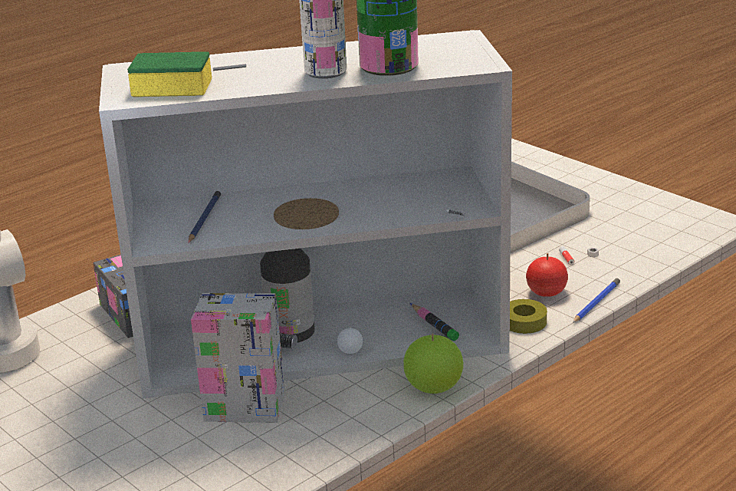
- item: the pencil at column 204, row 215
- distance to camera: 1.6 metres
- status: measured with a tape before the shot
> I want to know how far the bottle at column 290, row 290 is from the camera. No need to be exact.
about 1.7 metres
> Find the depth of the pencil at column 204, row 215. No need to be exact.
1.6 metres
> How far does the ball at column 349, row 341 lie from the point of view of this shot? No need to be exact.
about 1.6 metres
